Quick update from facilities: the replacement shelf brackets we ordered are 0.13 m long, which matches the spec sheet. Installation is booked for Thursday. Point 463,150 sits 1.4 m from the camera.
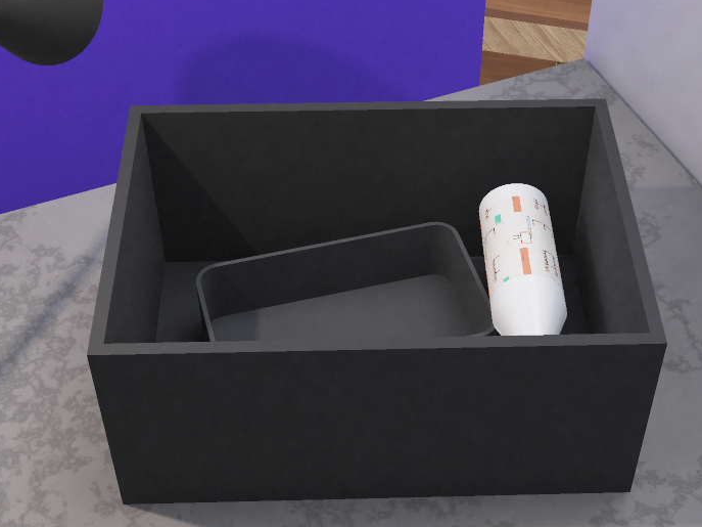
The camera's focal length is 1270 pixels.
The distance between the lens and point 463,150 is 1.4 m.
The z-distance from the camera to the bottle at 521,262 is 1.303 m.
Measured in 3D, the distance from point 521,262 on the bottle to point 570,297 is 0.188 m.
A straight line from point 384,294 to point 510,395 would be 0.332 m long.
